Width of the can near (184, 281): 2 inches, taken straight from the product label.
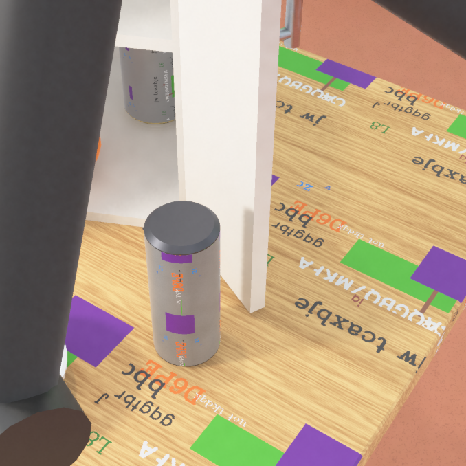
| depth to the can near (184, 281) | 23.8 inches |
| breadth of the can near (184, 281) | 2 inches |
